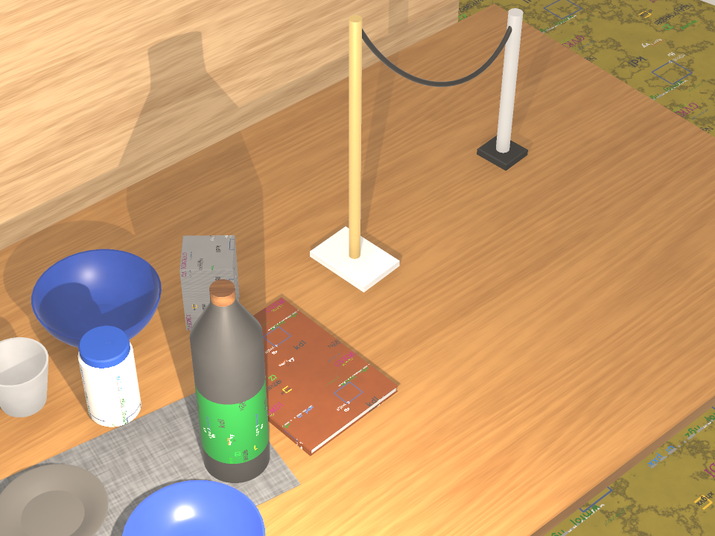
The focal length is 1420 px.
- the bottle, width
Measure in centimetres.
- 9cm or so.
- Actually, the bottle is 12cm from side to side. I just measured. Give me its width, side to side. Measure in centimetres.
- No need to estimate: it's 12cm.
